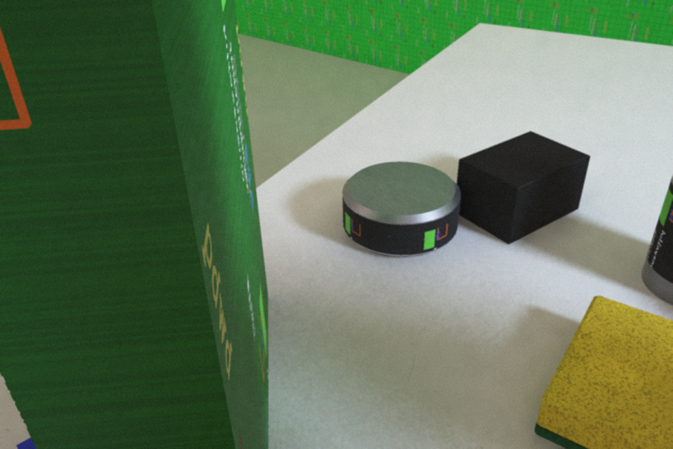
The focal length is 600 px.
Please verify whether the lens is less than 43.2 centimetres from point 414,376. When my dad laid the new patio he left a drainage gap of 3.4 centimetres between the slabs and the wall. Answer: yes
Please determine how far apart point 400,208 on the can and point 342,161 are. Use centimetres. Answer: 14.8 centimetres
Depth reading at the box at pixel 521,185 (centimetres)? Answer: 40.6 centimetres
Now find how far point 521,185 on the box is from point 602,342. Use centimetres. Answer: 12.9 centimetres
